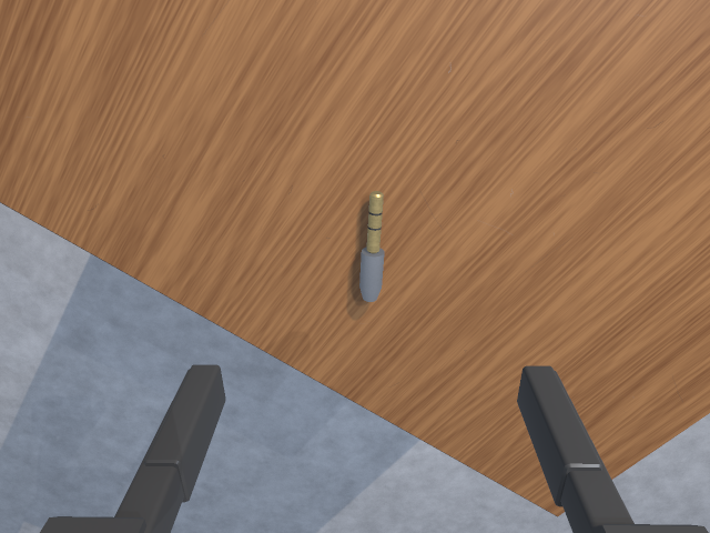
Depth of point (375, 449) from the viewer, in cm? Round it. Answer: 149
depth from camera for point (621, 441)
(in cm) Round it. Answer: 31
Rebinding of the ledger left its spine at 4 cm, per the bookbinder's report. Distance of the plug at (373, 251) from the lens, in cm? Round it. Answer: 24
